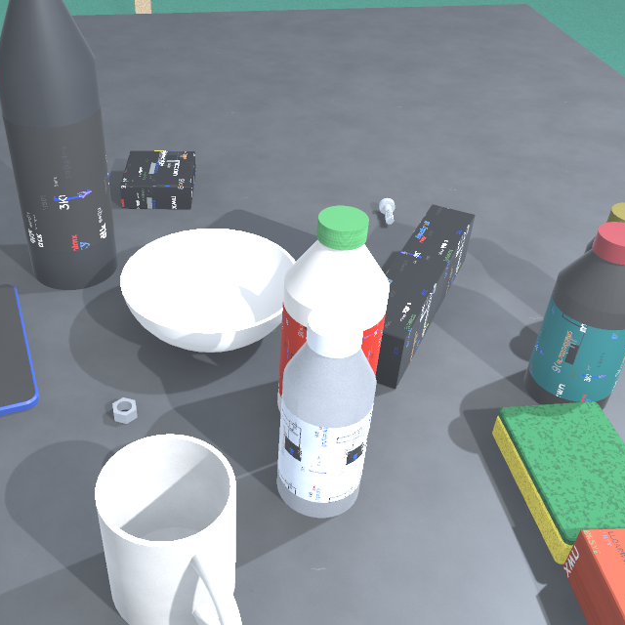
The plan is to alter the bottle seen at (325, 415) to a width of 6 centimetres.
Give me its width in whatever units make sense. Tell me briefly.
Somewhere near 5 centimetres.
